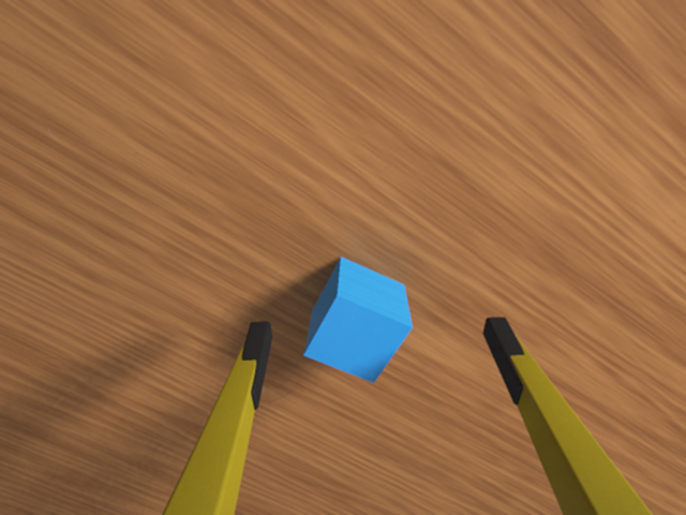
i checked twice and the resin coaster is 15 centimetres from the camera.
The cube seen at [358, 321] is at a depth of 12.5 centimetres.
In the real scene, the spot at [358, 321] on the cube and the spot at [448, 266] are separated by 4.3 centimetres, point to point.
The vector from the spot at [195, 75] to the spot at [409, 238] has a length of 8.6 centimetres.
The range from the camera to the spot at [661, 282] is 14.5 centimetres.
